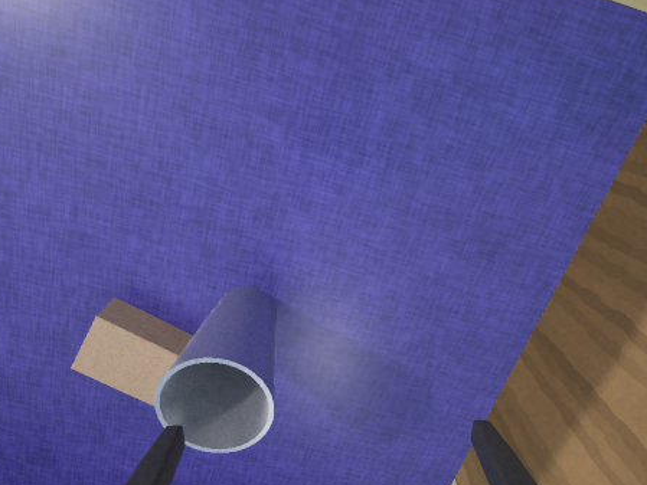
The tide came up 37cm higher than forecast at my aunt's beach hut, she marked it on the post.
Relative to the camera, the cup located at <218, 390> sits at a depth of 29cm.
